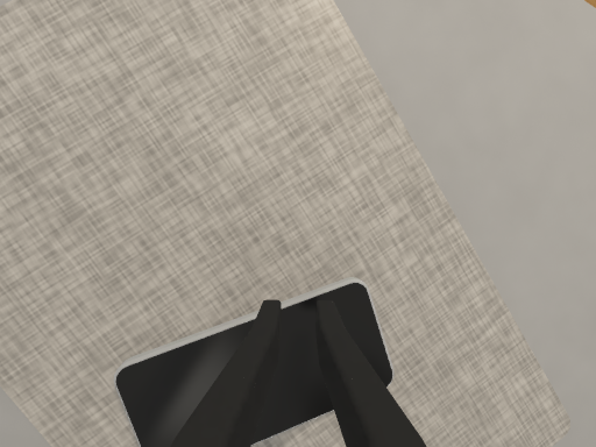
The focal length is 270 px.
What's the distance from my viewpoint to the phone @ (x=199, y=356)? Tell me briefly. Somewhere near 154 millimetres.
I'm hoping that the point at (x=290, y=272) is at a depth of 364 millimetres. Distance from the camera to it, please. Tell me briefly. Roughly 168 millimetres from the viewpoint.
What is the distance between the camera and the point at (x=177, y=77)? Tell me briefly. Roughly 154 millimetres from the viewpoint.
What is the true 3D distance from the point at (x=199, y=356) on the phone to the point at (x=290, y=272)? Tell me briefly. I get 70 millimetres.
